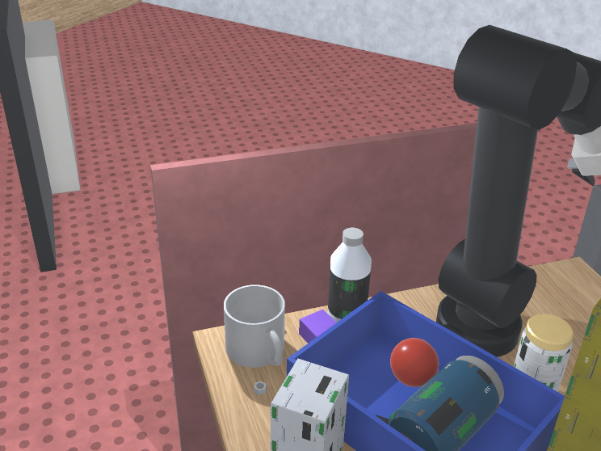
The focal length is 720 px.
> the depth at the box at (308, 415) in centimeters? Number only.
79.7
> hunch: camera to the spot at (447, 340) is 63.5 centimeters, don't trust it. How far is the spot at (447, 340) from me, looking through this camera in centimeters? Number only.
100.1
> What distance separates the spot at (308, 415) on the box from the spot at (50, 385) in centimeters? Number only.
141.6
